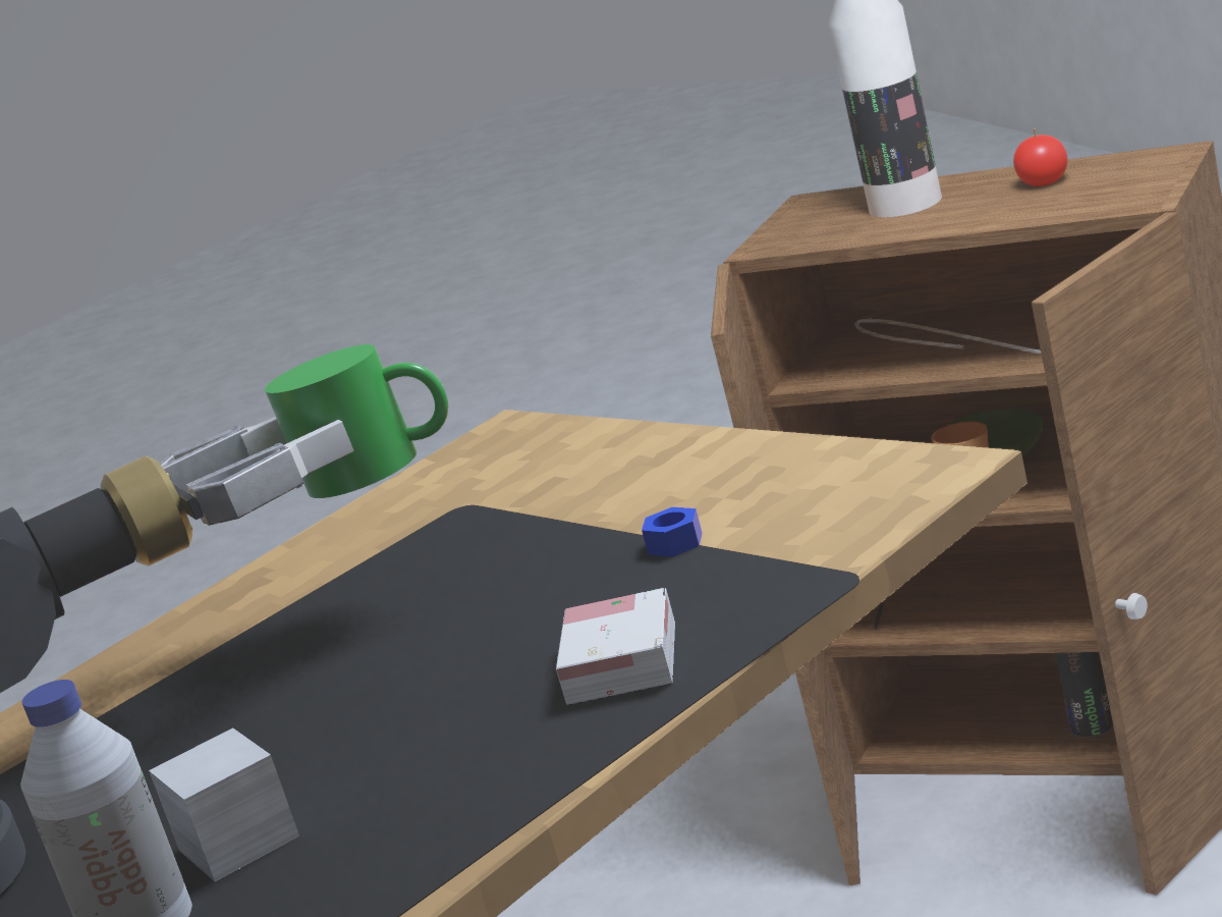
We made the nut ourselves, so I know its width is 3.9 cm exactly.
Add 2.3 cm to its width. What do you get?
6.2 cm
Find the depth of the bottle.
112.9 cm
